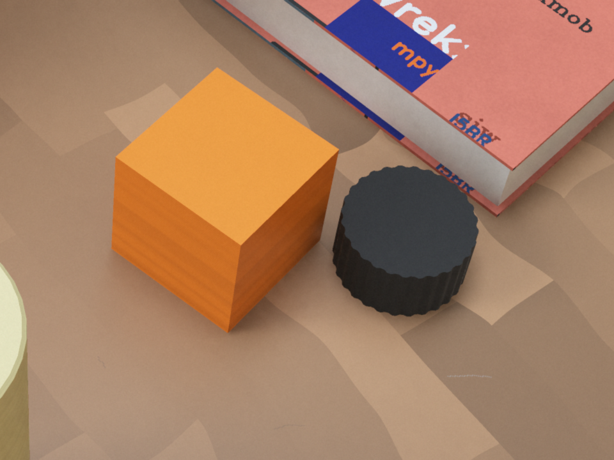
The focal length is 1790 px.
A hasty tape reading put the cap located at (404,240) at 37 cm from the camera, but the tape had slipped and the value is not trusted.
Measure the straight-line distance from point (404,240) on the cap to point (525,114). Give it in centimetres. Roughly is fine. 5 cm.
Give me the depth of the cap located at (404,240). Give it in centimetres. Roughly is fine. 39 cm.
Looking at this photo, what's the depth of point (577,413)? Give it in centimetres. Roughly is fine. 39 cm.
